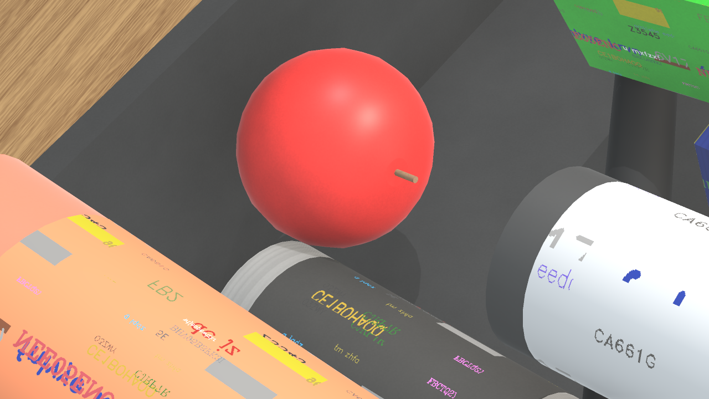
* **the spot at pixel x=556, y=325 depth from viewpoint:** 49cm
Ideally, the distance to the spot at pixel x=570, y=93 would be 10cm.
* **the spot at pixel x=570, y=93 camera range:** 72cm
